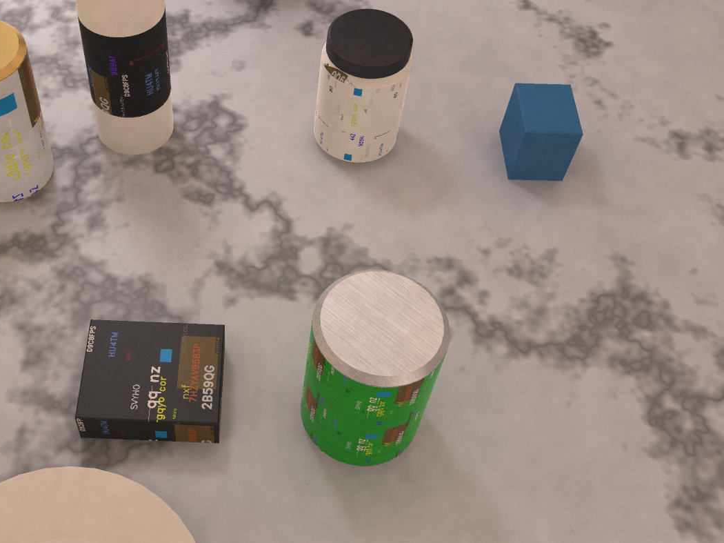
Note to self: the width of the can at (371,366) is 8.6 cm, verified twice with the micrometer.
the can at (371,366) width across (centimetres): 8.6
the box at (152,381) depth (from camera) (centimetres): 68.6
